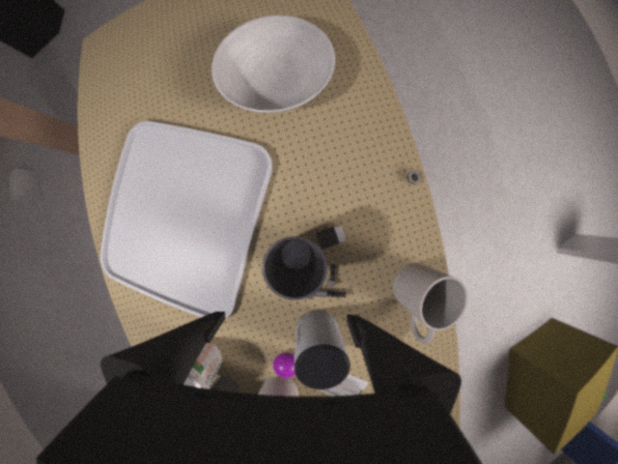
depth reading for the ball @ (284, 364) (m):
0.36
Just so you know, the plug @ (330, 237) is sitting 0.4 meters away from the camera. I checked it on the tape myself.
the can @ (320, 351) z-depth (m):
0.29
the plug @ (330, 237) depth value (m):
0.4
